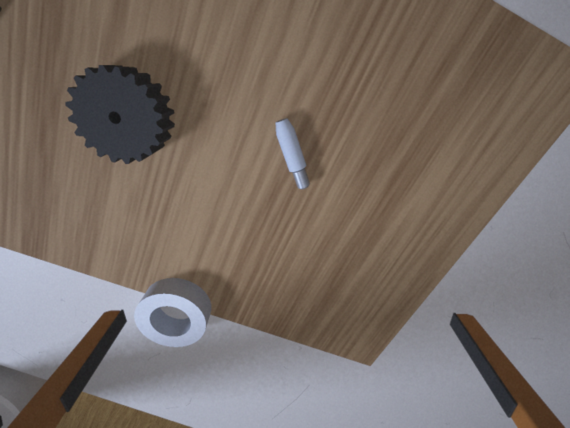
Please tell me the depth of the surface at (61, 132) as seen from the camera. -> Estimated at 192mm.
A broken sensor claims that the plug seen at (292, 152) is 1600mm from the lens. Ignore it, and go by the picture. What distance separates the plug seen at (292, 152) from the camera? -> Close to 185mm.
